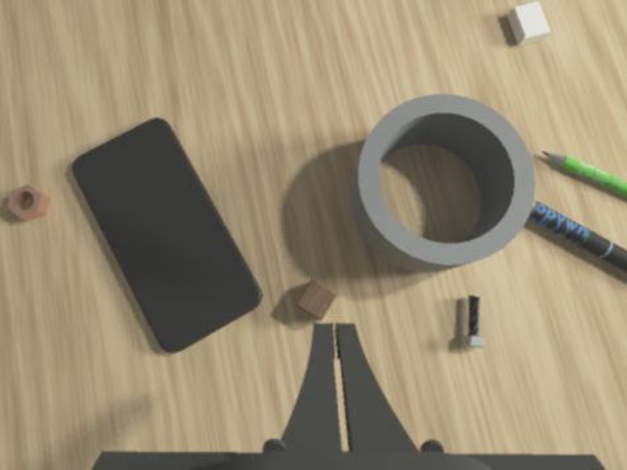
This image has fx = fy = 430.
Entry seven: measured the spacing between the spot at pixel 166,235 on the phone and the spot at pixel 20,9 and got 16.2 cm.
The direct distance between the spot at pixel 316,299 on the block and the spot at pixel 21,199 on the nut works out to 16.3 cm.
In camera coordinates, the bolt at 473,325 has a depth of 21.3 cm.
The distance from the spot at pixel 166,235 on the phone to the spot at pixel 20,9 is 16.2 cm.
